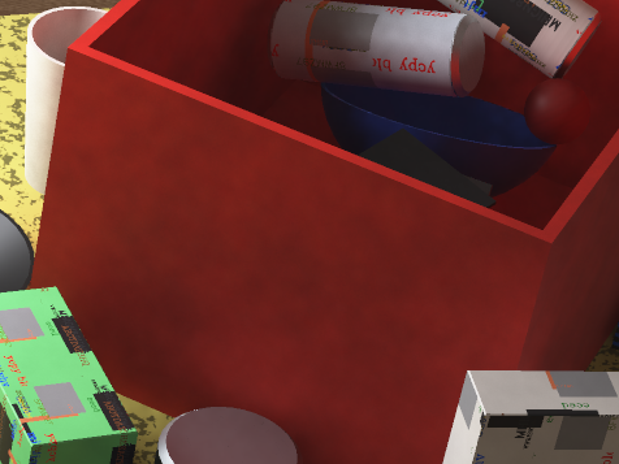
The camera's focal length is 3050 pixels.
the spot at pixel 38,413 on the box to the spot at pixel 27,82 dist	1 foot.
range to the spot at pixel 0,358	6 feet.
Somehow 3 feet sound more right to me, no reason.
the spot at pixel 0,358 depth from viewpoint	6 feet.
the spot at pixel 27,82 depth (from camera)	6 feet.
